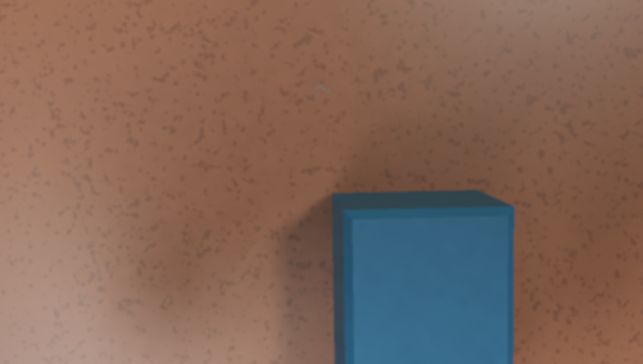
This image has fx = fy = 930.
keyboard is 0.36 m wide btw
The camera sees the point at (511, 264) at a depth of 0.165 m.
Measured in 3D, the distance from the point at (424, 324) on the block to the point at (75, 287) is 0.075 m.
